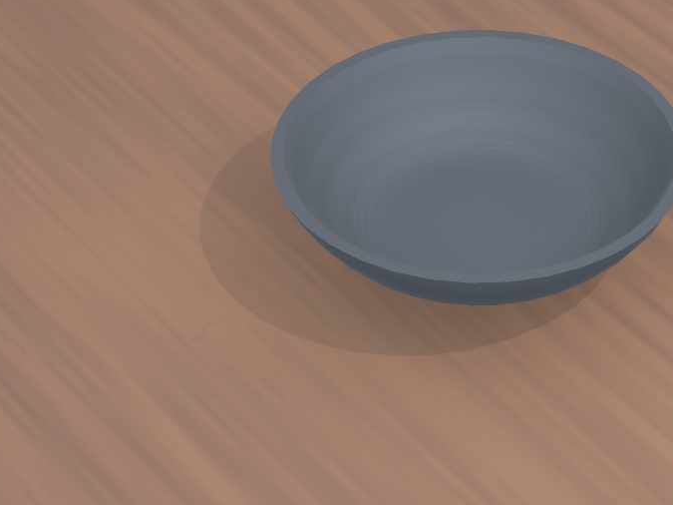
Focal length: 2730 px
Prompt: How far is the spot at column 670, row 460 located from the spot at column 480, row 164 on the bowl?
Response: 10.5 cm

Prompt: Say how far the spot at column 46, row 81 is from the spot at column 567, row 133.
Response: 13.3 cm

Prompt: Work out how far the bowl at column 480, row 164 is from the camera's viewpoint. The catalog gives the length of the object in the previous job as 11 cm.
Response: 64.3 cm

